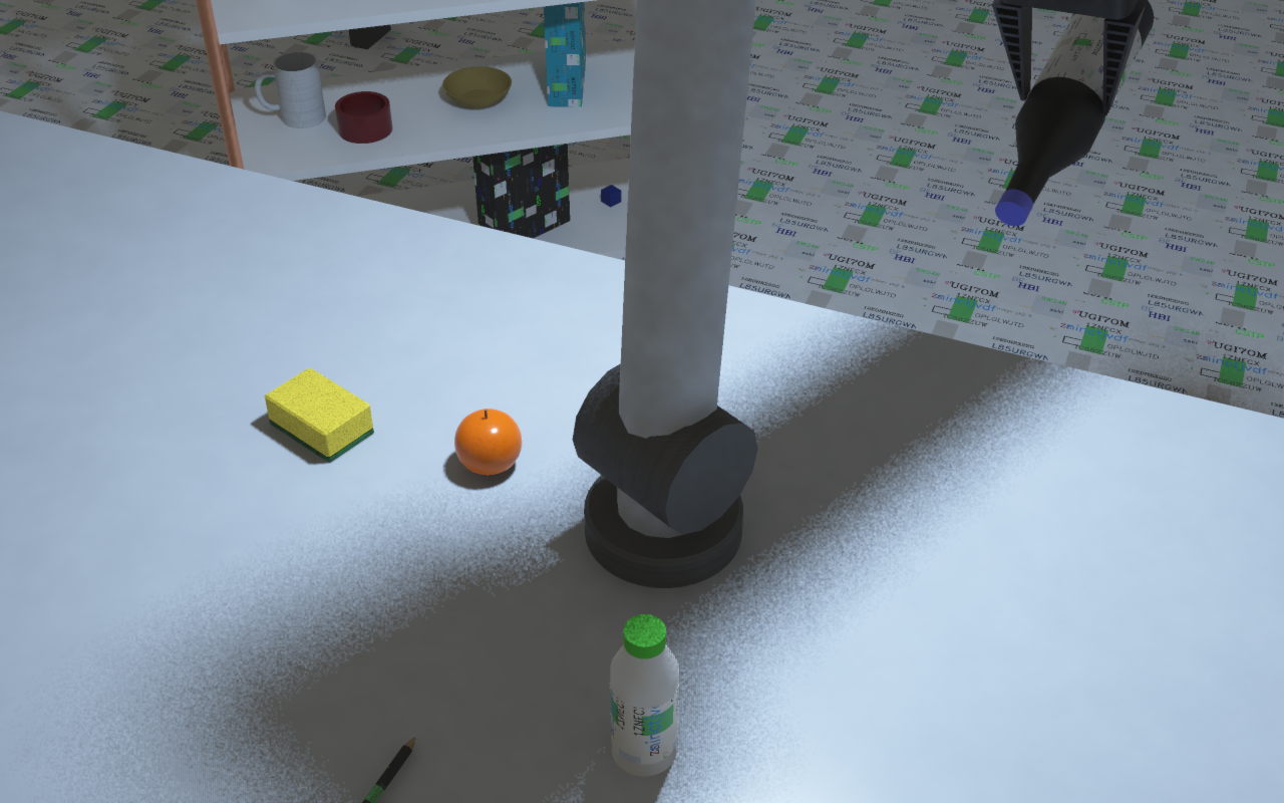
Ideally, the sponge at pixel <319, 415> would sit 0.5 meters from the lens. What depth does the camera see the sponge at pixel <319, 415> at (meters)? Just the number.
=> 1.38
